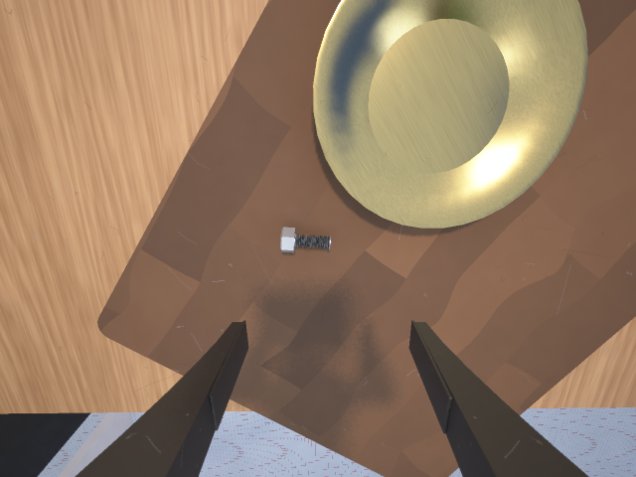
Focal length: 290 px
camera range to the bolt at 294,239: 19.1 centimeters
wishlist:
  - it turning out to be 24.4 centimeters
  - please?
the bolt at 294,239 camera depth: 19.1 centimeters
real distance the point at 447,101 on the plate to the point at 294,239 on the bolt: 12.8 centimeters
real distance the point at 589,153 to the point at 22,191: 38 centimeters
